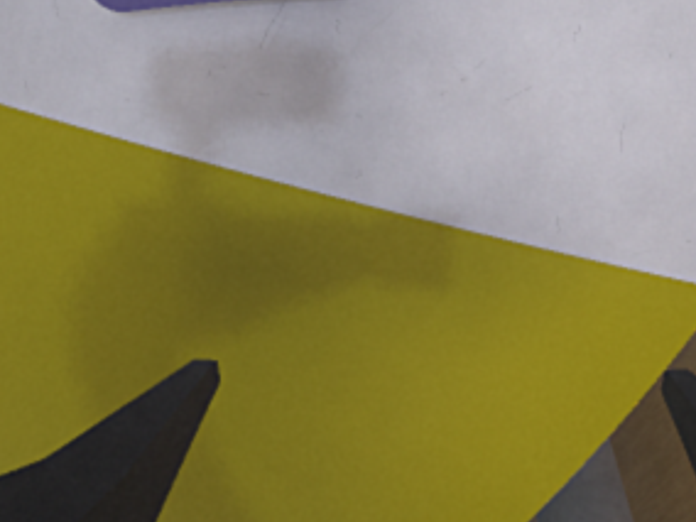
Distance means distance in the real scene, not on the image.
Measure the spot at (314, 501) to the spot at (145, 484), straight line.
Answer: 9.4in
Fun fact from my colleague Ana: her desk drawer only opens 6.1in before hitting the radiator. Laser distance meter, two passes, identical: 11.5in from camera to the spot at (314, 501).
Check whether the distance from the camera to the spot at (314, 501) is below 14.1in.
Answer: yep
